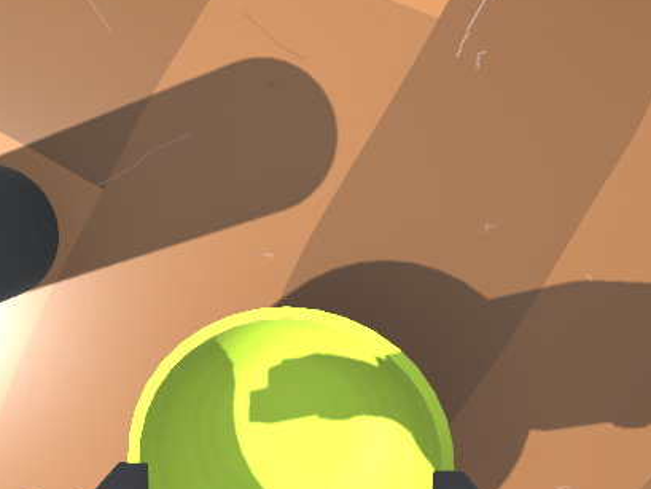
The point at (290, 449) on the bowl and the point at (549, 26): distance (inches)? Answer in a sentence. I get 5.4 inches.
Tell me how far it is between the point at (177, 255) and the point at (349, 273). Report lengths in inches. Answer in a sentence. I get 2 inches.
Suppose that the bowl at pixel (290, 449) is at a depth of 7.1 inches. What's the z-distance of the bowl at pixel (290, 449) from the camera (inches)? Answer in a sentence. The answer is 7.1 inches.
